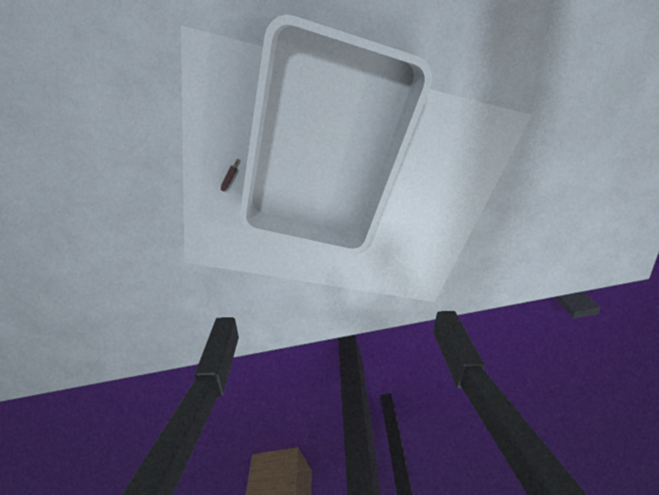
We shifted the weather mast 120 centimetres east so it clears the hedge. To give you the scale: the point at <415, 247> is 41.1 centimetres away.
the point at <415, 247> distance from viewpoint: 41.1 centimetres.
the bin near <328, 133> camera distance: 33.2 centimetres.
